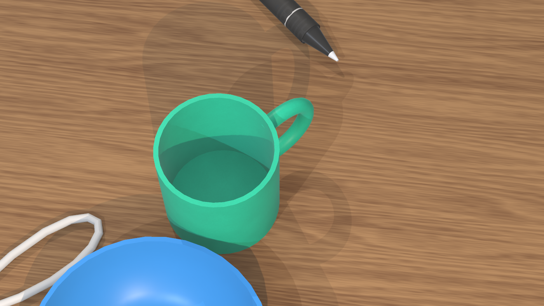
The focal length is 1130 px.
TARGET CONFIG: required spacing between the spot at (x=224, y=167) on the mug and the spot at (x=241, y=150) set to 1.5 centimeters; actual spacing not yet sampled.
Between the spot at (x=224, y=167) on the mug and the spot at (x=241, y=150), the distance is 1.6 centimeters.
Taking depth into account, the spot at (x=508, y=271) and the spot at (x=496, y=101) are 12.2 centimeters apart.
